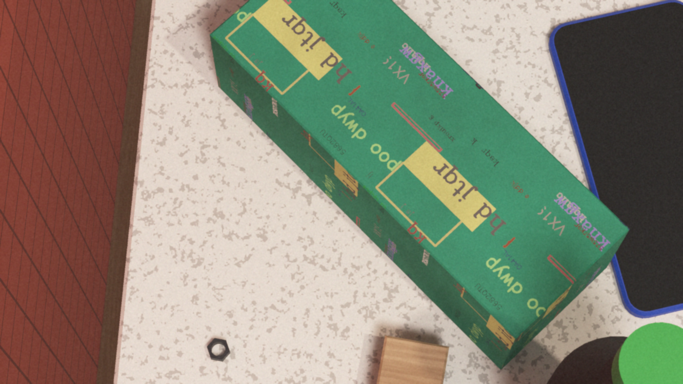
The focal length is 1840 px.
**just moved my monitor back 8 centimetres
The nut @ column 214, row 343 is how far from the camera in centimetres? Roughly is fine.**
It's roughly 86 centimetres from the lens.

